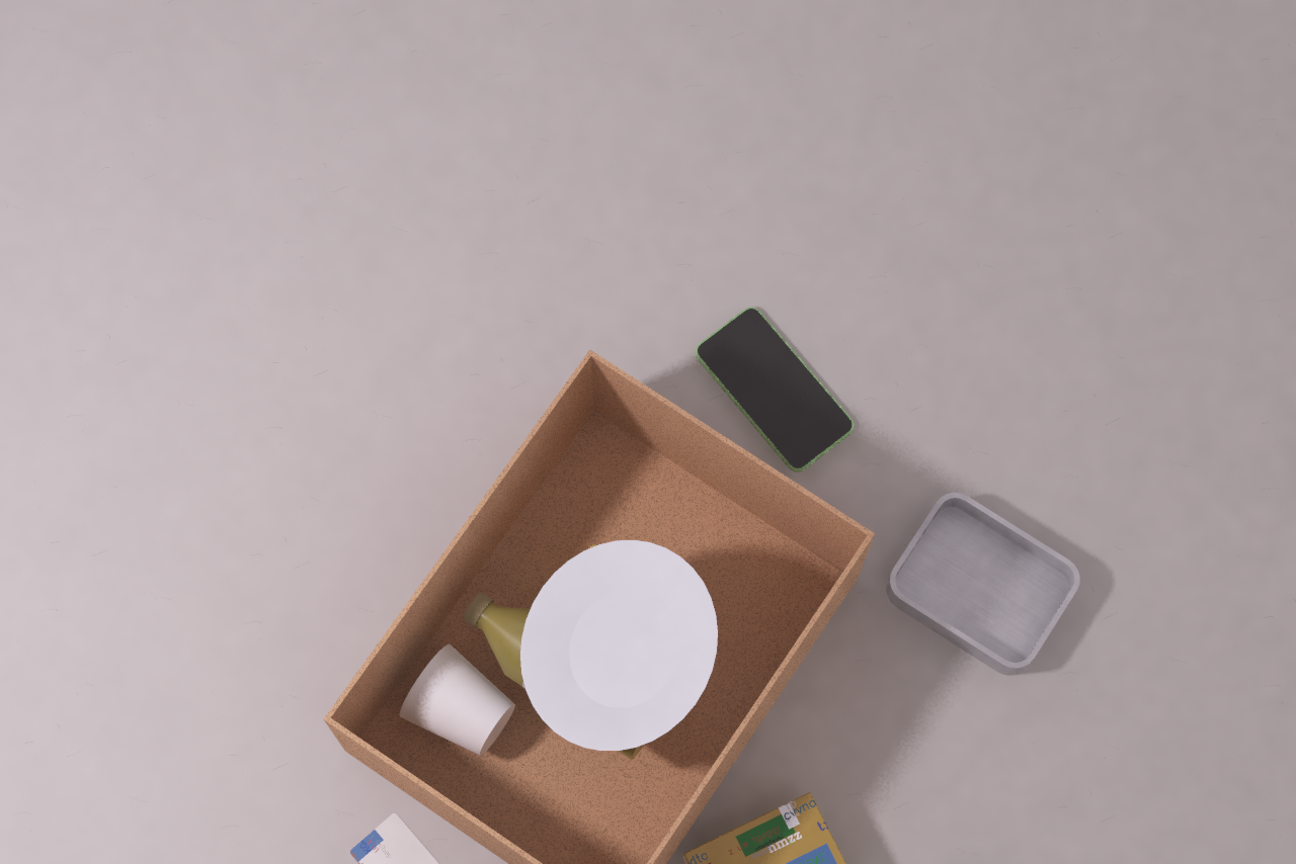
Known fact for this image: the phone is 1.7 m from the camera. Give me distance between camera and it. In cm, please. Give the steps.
Distance ~ 170.0 cm (given)
No estimate is needed, so the answer is 170.0 cm.
